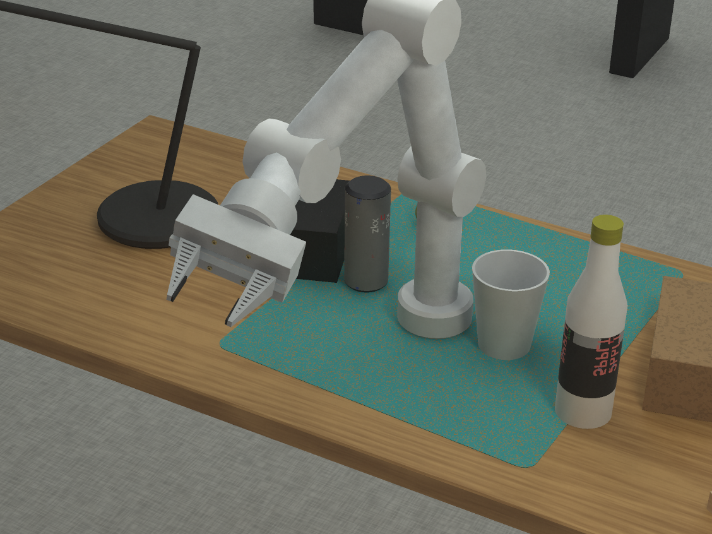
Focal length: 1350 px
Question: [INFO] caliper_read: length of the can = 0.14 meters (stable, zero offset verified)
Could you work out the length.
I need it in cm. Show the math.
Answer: Actual size ≈ 14.0 cm (given)
Answer: 14.0 cm
